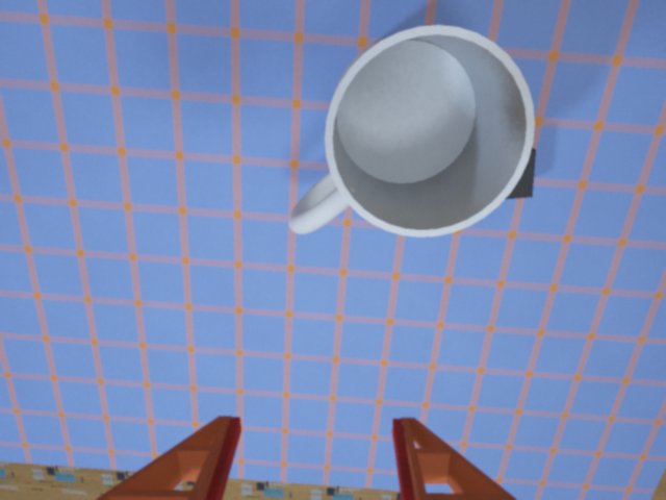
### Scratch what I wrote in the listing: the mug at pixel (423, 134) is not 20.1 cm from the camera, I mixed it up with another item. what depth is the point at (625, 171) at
26.9 cm

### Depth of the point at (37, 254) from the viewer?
30 cm

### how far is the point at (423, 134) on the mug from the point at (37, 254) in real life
25.2 cm

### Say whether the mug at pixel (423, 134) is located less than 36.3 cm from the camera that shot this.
Yes

